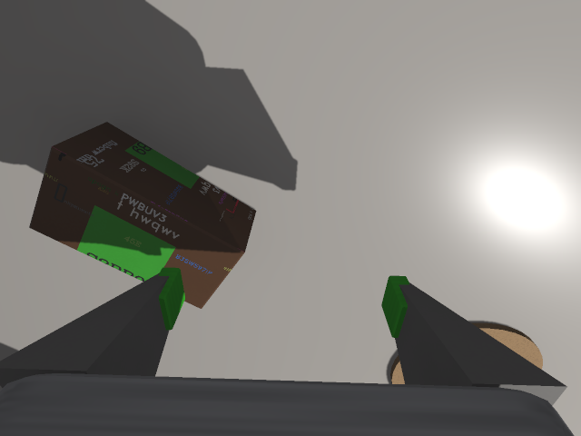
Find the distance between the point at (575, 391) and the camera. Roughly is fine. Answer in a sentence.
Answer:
It's about 21 cm away.
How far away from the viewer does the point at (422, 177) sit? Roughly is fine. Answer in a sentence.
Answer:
That's 14 cm.
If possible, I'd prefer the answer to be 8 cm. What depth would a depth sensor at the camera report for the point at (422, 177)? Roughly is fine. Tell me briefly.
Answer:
14 cm, roughly.
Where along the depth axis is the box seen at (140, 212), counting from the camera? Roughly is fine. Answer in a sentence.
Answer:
The depth is 11 cm.
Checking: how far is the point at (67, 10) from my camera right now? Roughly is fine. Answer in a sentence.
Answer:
I'd say 11 cm.
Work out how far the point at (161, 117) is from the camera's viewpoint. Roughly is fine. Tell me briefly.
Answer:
Approximately 13 cm.
